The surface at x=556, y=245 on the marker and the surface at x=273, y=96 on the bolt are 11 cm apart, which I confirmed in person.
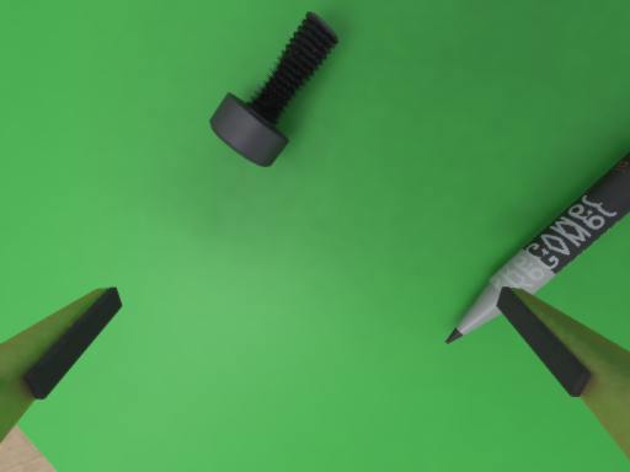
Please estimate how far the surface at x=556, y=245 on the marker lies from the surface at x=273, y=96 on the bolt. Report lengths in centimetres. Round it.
11 cm.
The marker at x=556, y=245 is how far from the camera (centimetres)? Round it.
11 cm.
